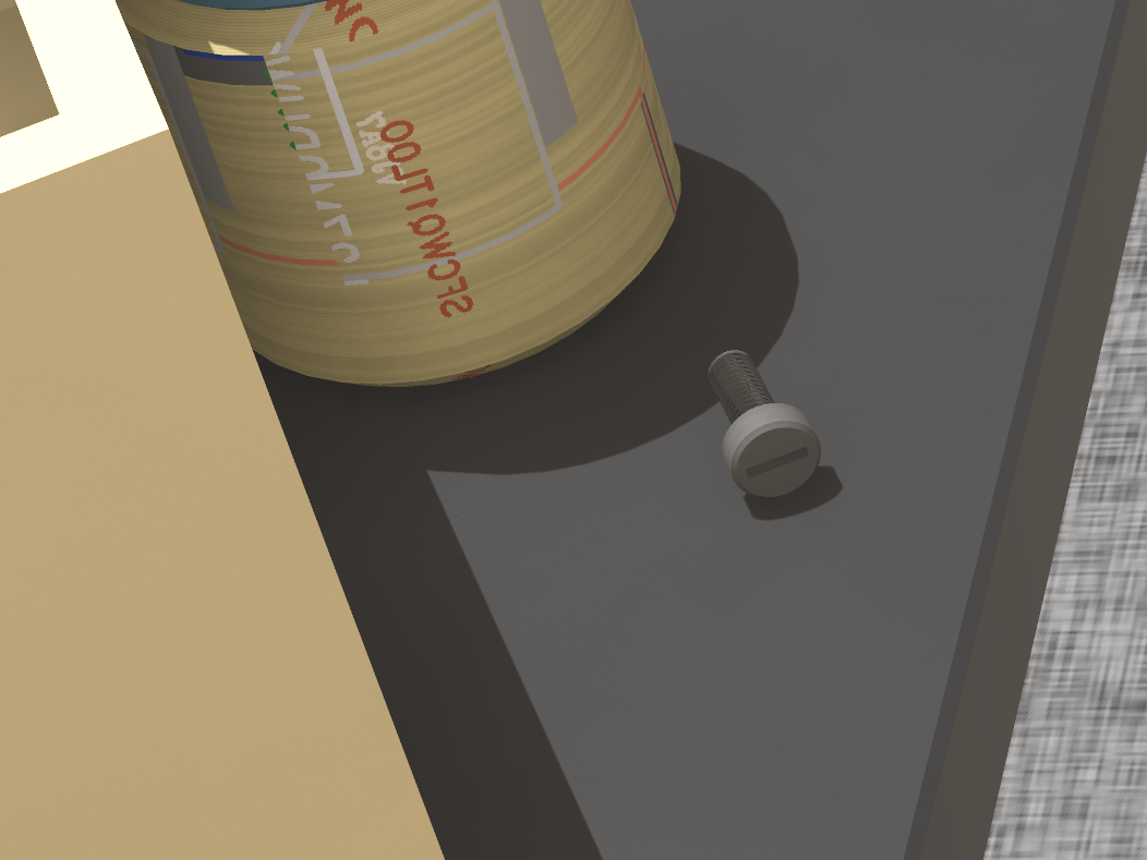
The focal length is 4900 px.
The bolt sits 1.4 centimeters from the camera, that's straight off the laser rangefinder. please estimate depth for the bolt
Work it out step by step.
1.4 centimeters can't be right, so I'll go by the picture.
Real size ≈ 1.2 cm
Endpoints: (724, 439), (791, 405)
Size in the image = √((791 - 724)² + (439 - 405)²) = 75 px
Distance from the camera = focal length · real size / size in the image = 4900 · 1.2 / 75 = 78.4 cm
